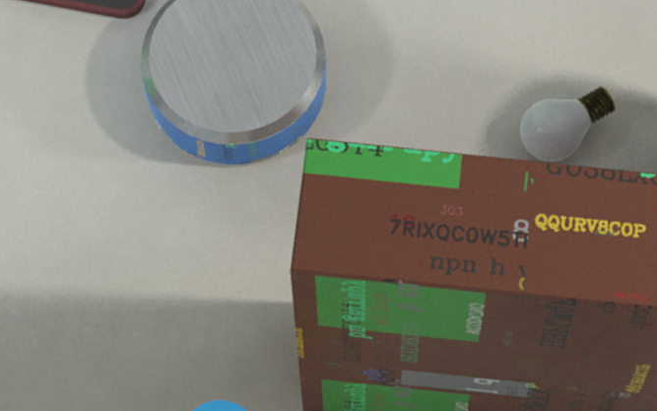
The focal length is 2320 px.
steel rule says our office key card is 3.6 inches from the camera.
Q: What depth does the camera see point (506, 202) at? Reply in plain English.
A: Estimated at 34 inches.
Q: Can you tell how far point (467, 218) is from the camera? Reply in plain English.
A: I'd say 33.9 inches.
